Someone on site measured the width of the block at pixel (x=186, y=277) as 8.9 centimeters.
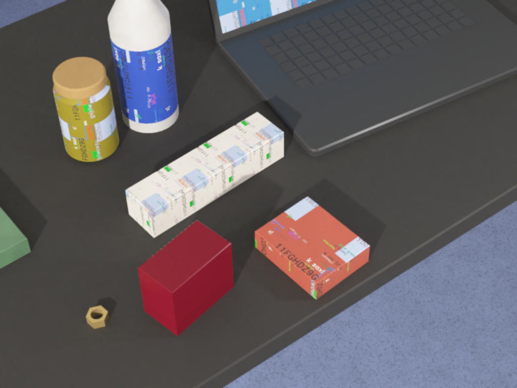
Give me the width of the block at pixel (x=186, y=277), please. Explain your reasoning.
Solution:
True size ~ 8.9 cm (as stated)
Answer: 8.9 cm
